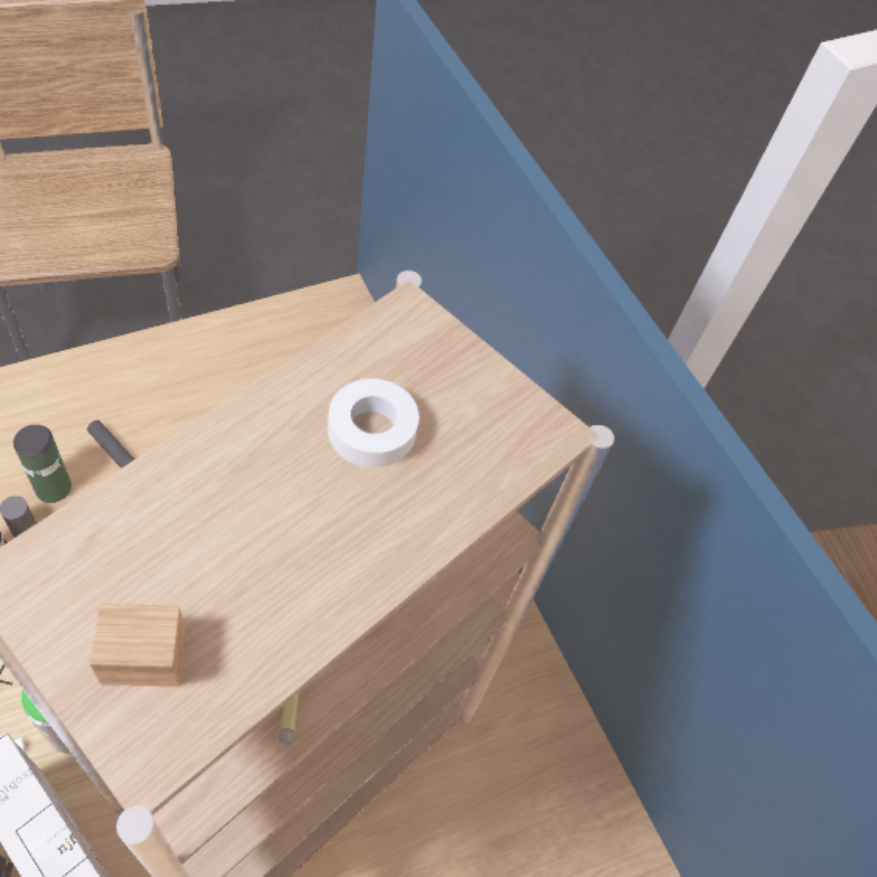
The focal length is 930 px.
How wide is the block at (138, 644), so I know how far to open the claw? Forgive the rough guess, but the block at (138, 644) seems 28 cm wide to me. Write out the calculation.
Depth ≈ 52.7 cm
Edges: (94, 643), (182, 646)
Span in the image = √((182 - 94)² + (646 - 643)²) = 88 px
True span = depth · span in the image / focal length = 52.7 · 88 / 930 = 5.0 cm
